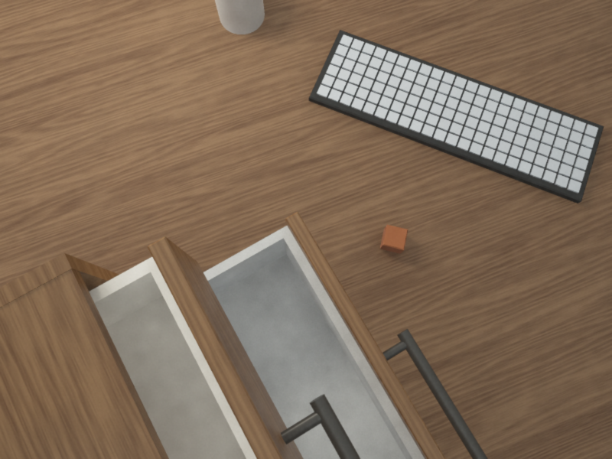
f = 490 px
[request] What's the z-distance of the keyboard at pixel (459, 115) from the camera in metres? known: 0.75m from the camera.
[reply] 0.75
